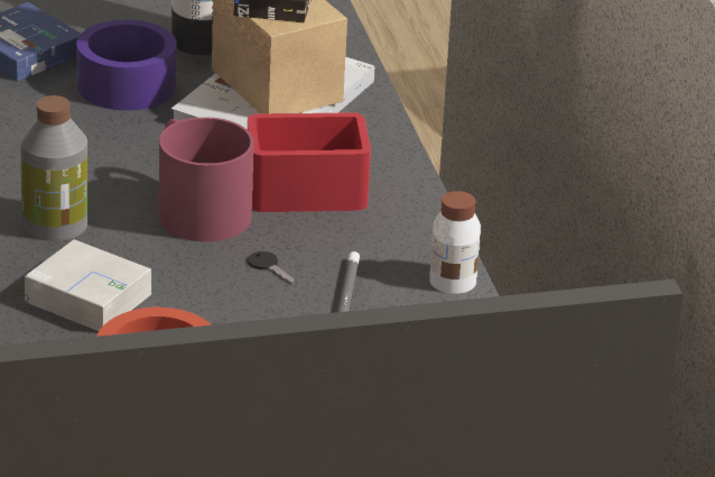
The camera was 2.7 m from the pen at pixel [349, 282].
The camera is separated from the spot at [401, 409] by 2.25 m.
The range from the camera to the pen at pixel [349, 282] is 2.7 m.
